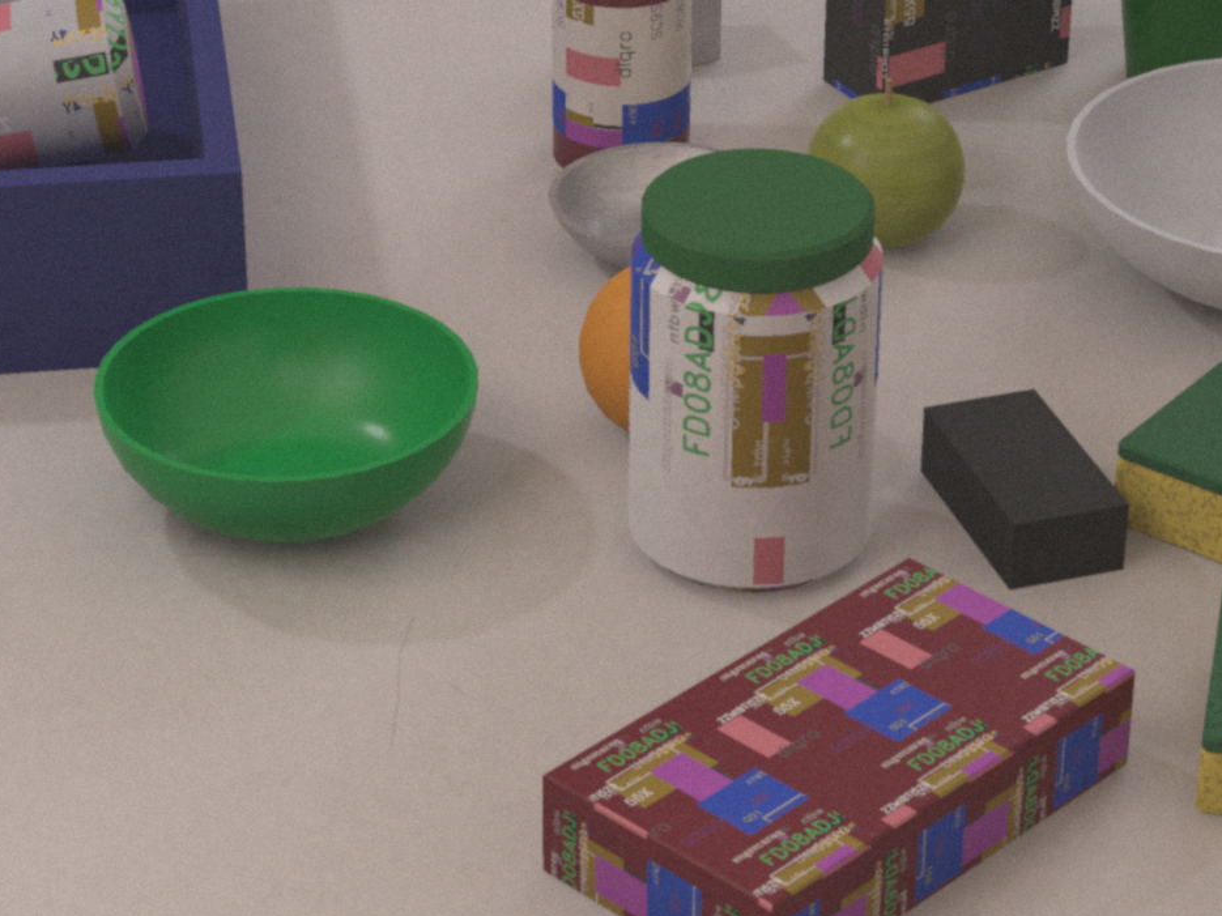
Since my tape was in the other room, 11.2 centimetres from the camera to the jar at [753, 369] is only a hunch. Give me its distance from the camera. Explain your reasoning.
Actual span ≈ 14.4 cm
Opposite edges: (754, 592), (757, 149)
Apparent span = √((757 - 754)² + (592 - 149)²) = 443 px
Focal length ≈ 4050 px
Distance = focal length · actual span / apparent span = 4050 · 14.4 / 443 = 131.6 cm
